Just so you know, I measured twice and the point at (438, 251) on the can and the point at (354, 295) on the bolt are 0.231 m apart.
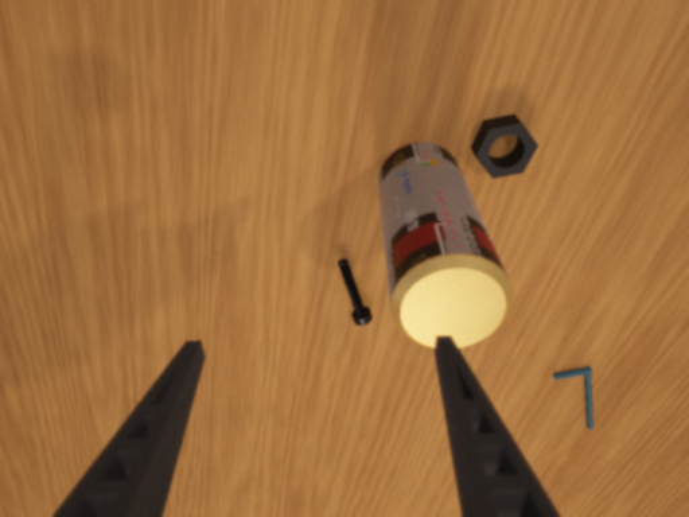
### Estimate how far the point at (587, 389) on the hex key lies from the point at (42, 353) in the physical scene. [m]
0.65

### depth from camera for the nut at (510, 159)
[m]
0.431

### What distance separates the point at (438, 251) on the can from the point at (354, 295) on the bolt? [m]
0.231

